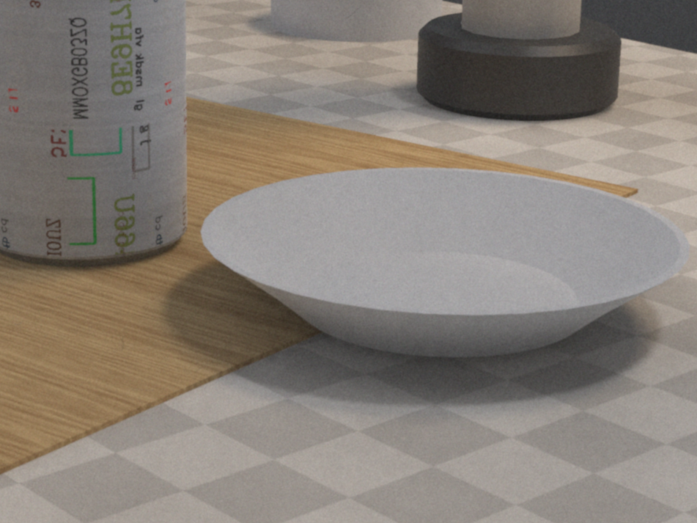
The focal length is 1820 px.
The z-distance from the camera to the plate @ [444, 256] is 25 inches.
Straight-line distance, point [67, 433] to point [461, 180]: 8 inches.
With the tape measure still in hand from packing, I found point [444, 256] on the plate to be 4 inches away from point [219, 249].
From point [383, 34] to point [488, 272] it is 17 inches.
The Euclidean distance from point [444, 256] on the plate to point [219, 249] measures 4 inches.
